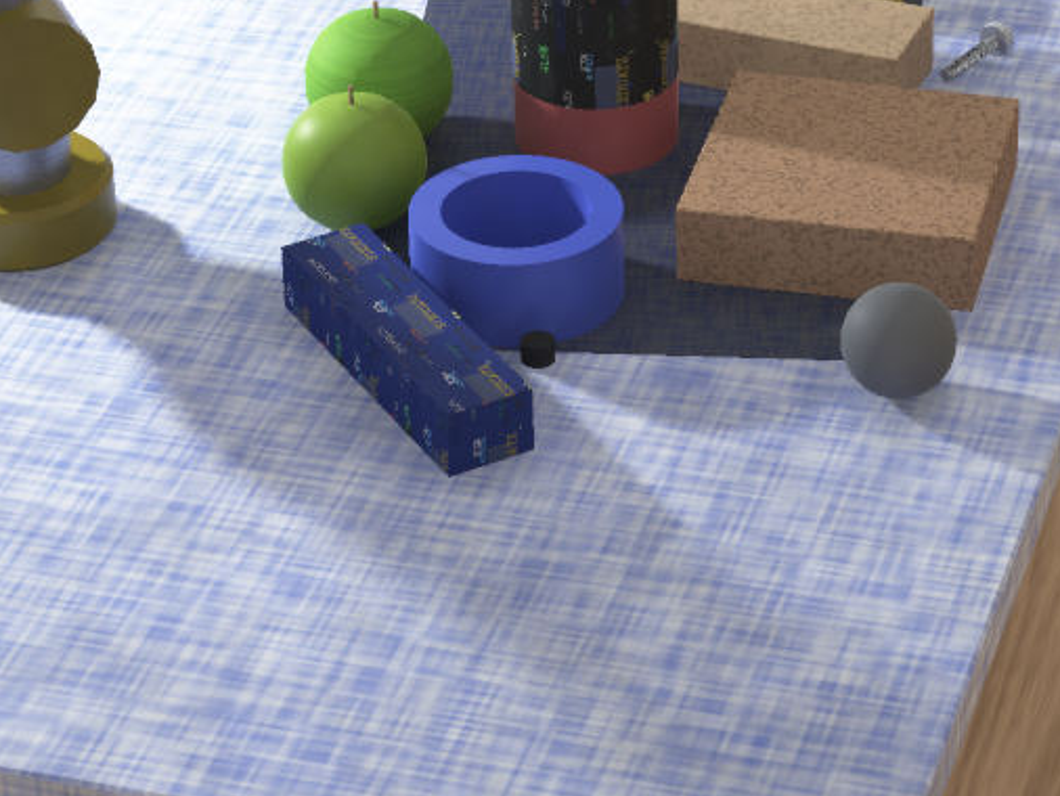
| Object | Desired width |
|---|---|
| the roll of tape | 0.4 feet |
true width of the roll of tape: 0.3 feet
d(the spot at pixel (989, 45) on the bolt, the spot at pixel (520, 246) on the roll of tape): 1.1 feet
